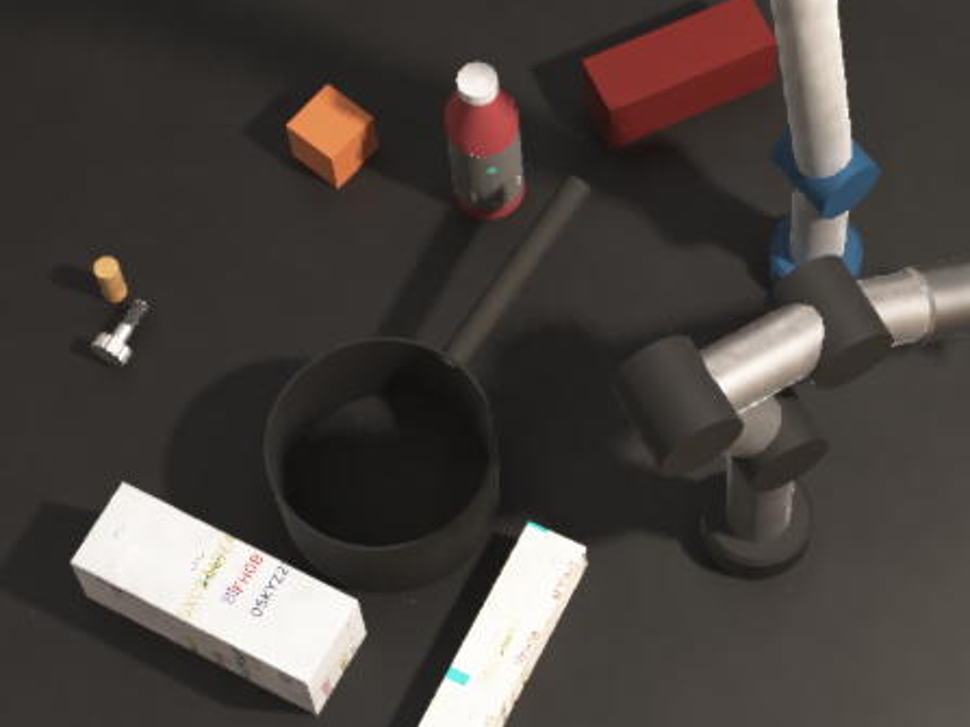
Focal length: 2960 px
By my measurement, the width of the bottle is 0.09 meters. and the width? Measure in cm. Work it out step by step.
True size ≈ 9.0 cm (as stated)
Answer: 9.0 cm
